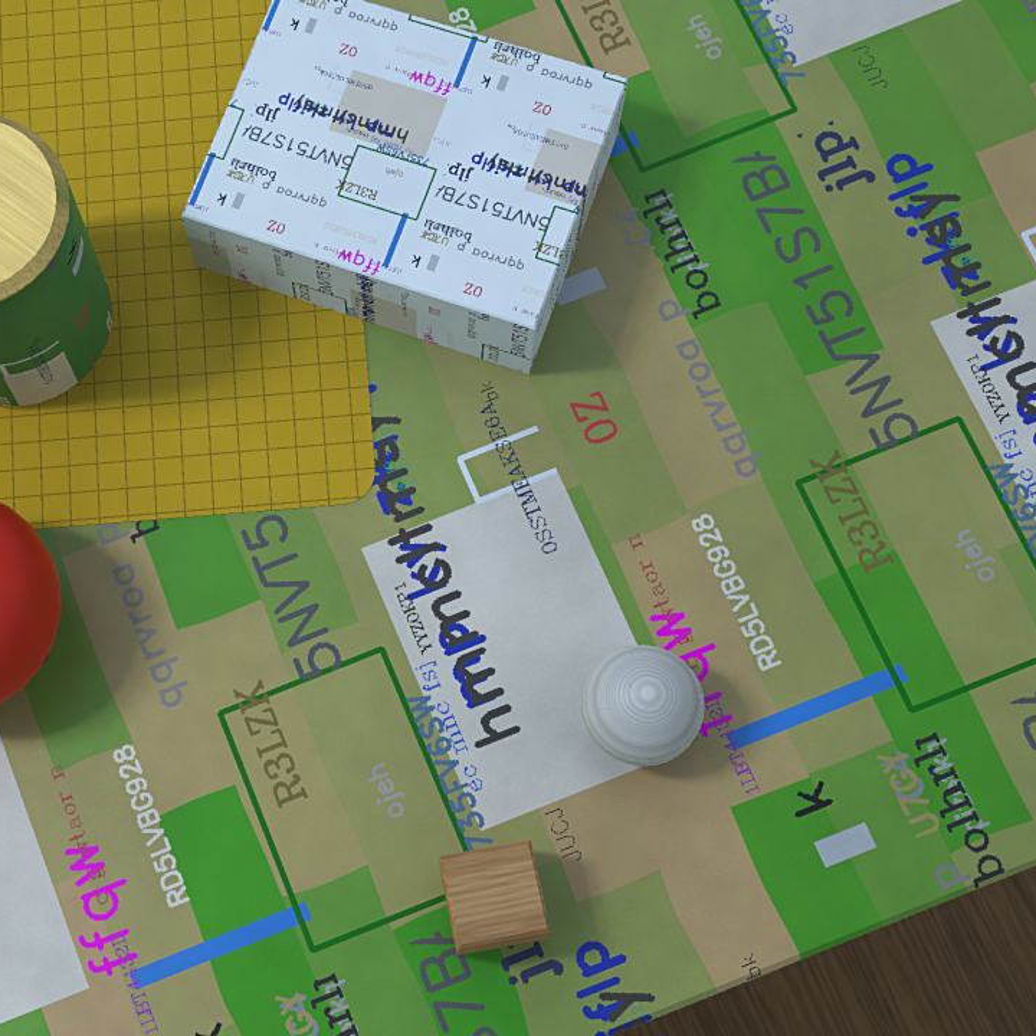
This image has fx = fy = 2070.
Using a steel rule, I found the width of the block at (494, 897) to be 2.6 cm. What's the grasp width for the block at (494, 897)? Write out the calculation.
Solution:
Actual span ≈ 2.6 cm (given)
So the width is 2.6 cm.
